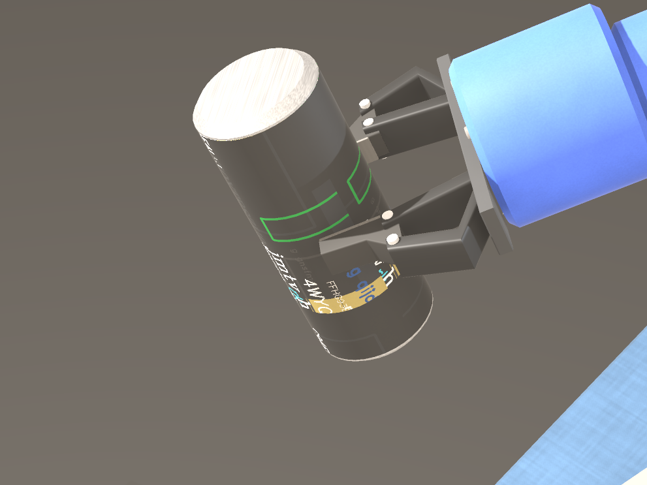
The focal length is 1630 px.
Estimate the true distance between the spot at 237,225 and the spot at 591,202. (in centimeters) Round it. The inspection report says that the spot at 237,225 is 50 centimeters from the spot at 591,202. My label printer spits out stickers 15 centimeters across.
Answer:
50 centimeters
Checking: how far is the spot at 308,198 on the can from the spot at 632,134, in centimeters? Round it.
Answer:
14 centimeters
